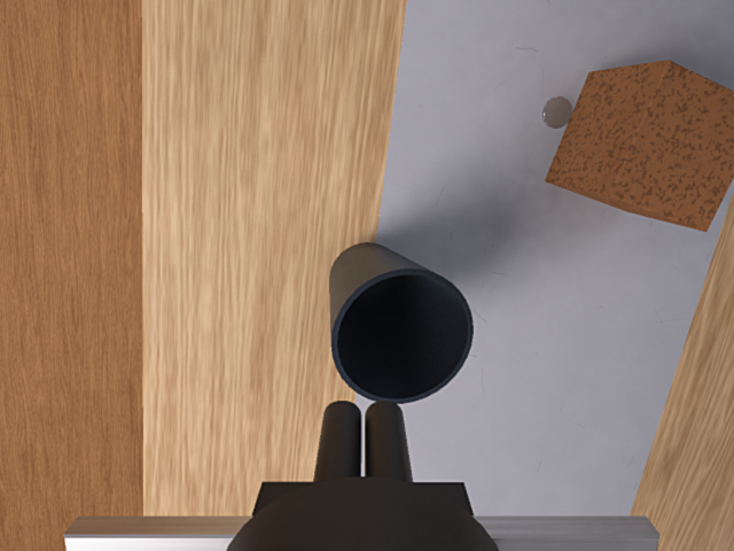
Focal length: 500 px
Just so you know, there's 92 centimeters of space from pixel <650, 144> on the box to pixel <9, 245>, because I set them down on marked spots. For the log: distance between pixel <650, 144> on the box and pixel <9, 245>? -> 92 centimeters
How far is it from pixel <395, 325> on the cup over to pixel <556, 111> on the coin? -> around 13.7 centimeters
